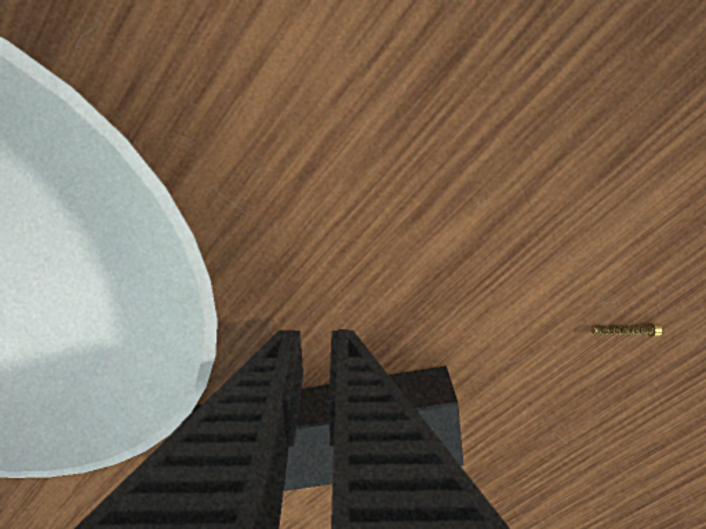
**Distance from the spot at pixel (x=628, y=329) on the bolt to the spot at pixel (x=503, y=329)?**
About 4cm.

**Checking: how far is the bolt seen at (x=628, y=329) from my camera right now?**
About 13.7cm.

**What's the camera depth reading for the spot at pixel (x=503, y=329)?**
About 13.9cm.

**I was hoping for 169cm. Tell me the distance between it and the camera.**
About 13.9cm.

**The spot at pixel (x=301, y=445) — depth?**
About 13.8cm.

